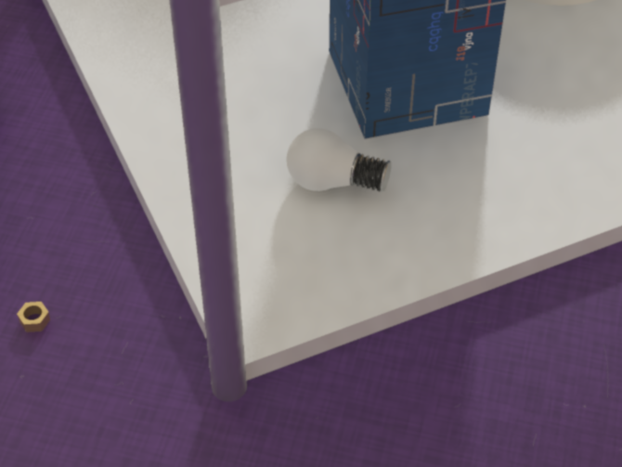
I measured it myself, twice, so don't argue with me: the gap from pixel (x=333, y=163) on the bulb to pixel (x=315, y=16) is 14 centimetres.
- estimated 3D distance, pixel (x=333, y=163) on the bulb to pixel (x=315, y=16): 14 centimetres
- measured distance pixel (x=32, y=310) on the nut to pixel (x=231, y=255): 14.8 centimetres
